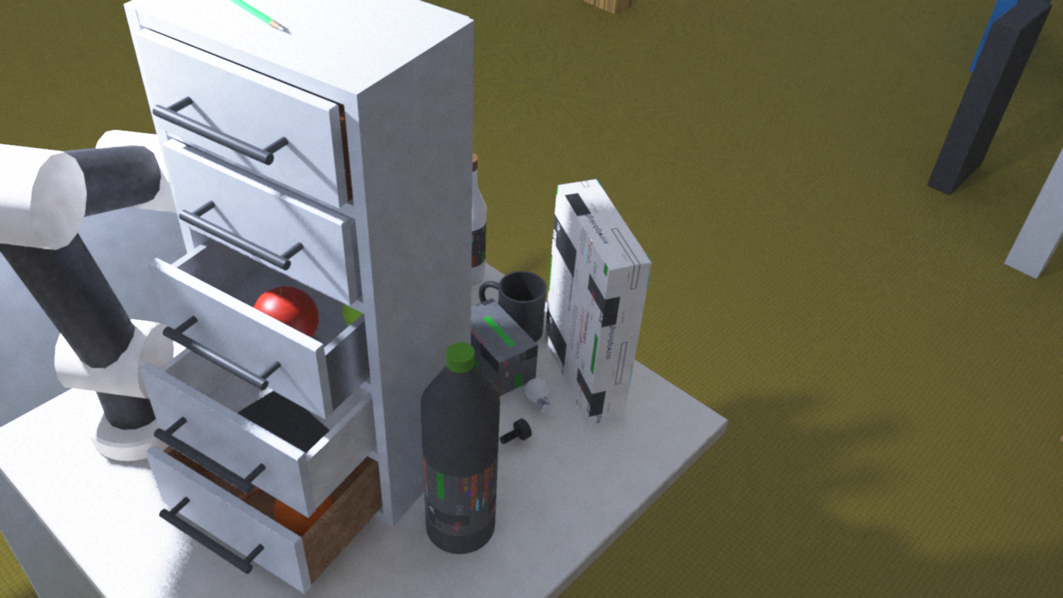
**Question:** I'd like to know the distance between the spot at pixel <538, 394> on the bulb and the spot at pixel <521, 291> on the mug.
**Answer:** It comes to 7.6 in.

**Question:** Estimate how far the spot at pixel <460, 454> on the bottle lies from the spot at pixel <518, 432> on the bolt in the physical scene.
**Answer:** It's about 10.4 in.

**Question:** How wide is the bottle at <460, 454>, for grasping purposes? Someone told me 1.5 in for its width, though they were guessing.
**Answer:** I'd estimate 3.3 in.

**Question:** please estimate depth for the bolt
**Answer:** Looks like 50.3 in.

